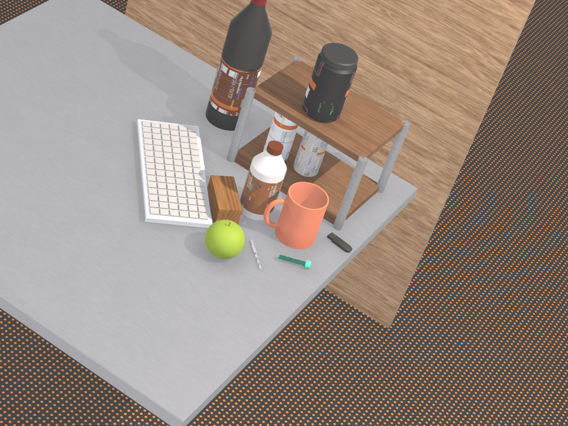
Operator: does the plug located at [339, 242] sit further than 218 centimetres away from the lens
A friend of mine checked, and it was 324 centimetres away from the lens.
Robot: yep
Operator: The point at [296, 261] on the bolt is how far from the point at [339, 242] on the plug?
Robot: about 15 centimetres
